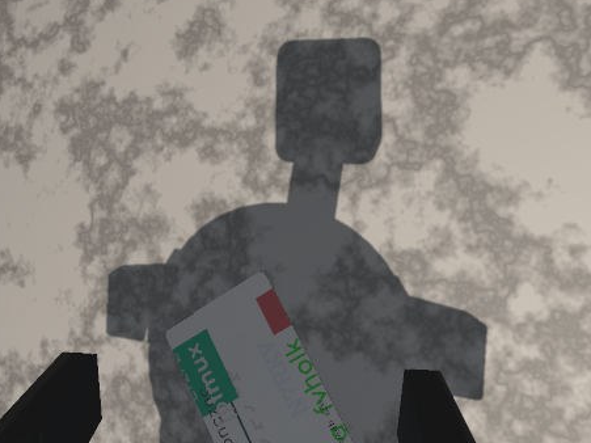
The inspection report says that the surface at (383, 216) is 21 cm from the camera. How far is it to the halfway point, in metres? 0.105 meters
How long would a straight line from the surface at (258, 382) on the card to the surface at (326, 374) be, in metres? 0.029 meters
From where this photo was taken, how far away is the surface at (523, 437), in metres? 0.188 meters
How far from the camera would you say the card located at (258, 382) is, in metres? 0.222 meters
